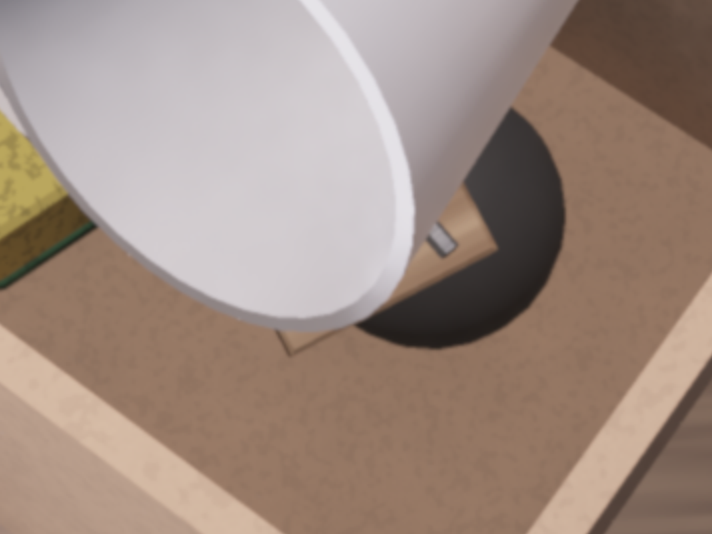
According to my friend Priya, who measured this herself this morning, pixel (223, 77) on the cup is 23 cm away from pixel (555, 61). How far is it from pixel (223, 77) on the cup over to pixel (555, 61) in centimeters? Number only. 23
